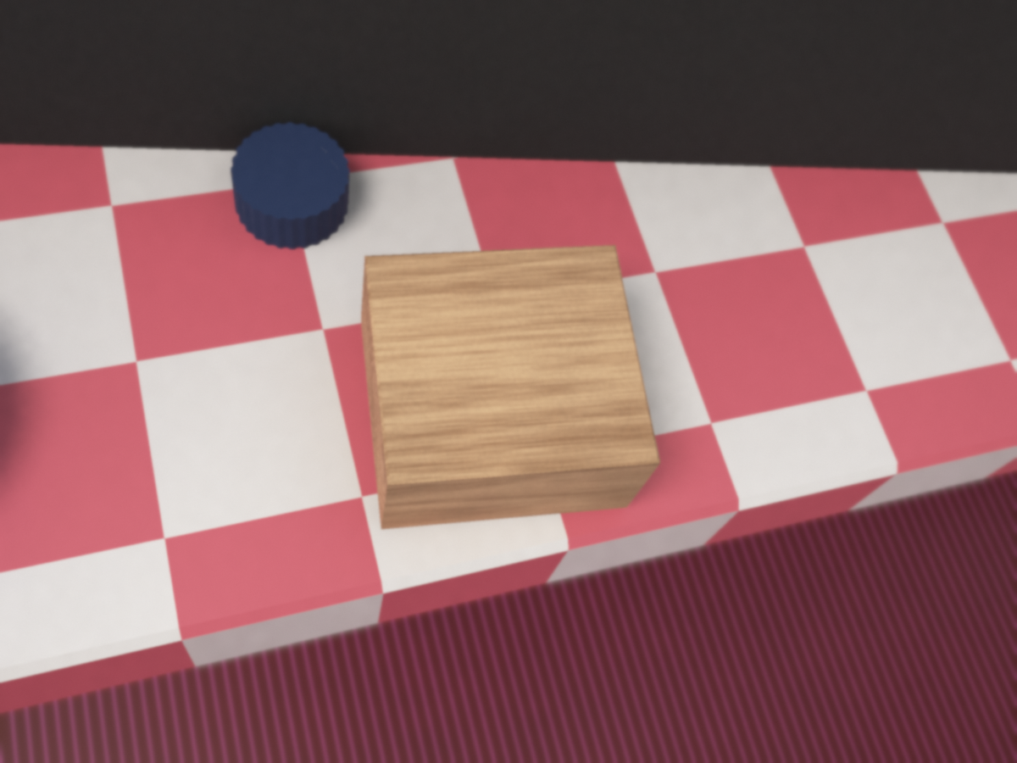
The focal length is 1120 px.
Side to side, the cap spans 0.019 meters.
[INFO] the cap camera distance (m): 0.186
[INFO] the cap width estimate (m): 0.019
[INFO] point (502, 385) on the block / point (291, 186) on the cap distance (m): 0.054
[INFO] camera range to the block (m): 0.163
